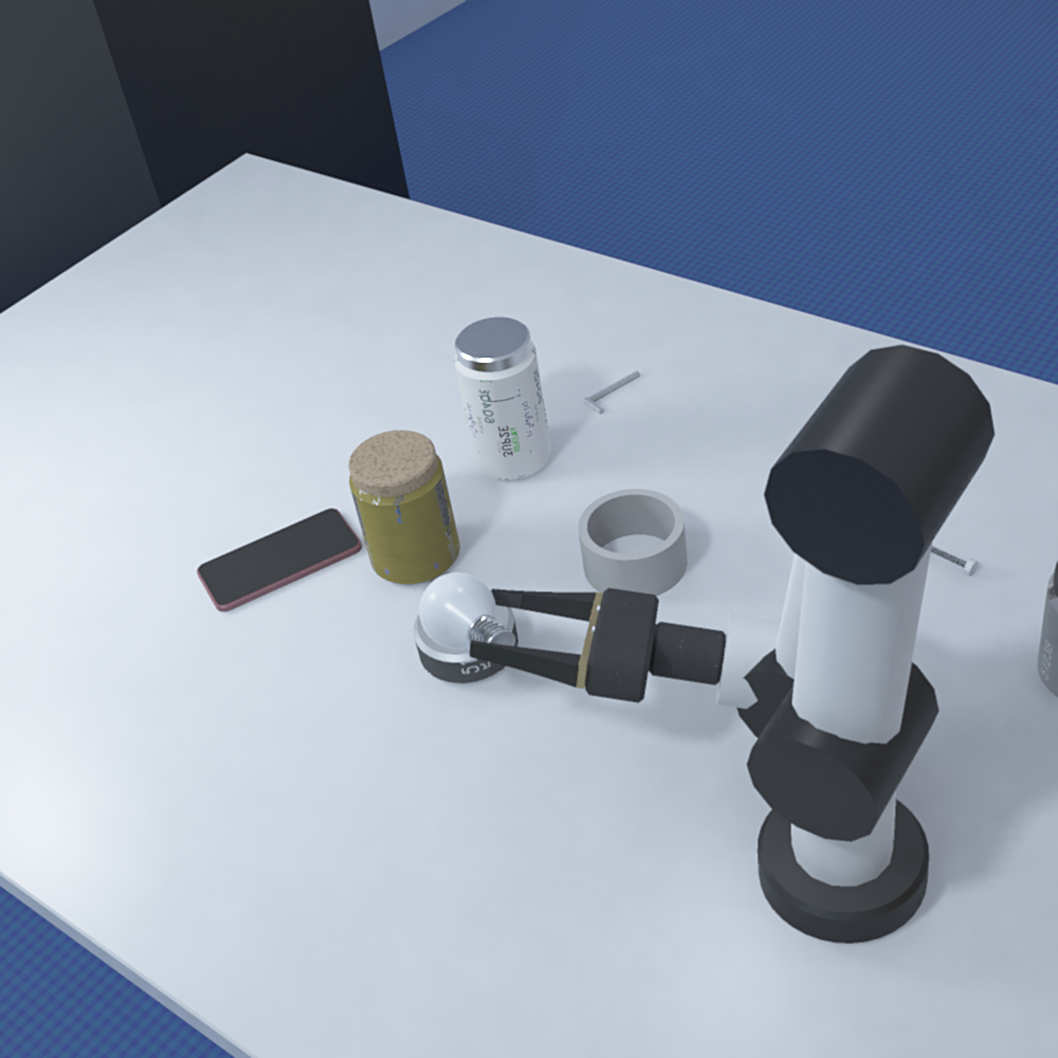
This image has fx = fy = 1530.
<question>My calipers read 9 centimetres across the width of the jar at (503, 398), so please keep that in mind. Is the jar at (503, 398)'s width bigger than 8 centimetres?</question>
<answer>Yes</answer>
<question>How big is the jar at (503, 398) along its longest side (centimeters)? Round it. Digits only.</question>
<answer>19</answer>
